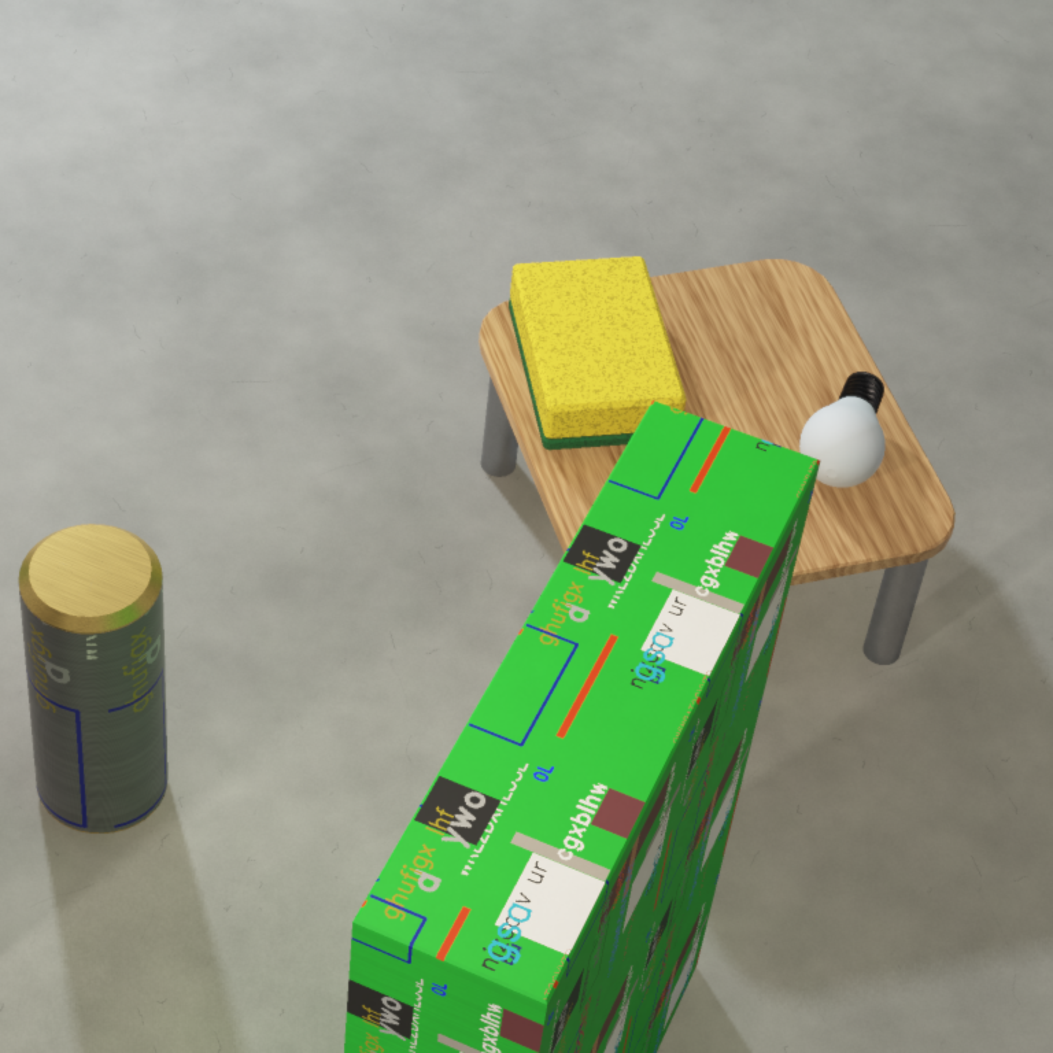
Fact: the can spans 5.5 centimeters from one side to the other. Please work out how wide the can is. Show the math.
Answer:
Actual size ≈ 5.5 cm (from the question)
So the width is 5.5 cm.
